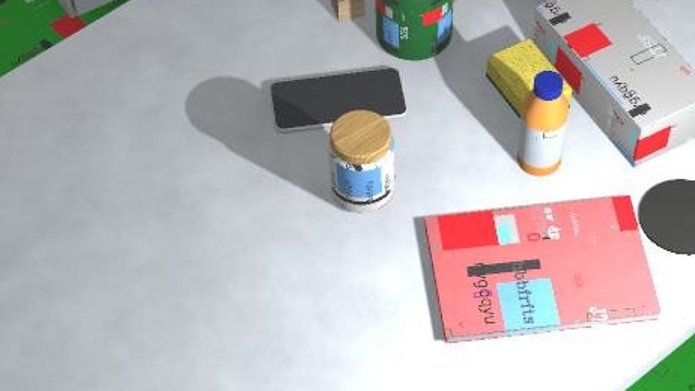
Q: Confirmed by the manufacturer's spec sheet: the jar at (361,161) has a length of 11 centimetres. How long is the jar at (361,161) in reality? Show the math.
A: Actual span = 11.0 cm, as given
There's nothing to calculate: the length is 11.0 cm.
